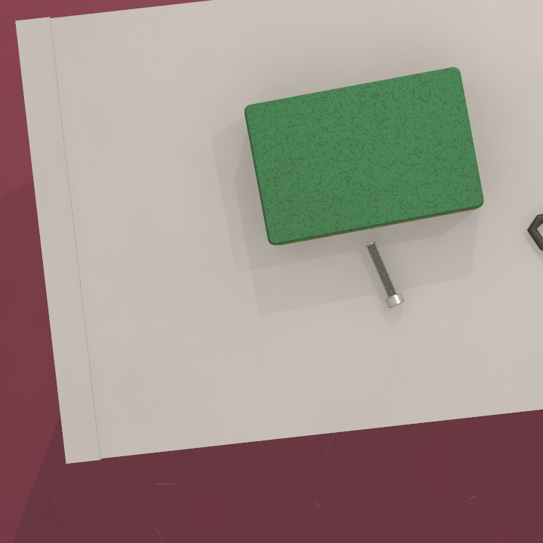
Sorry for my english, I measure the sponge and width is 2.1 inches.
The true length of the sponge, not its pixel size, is 3.2 inches.
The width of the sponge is 2.1 inches.
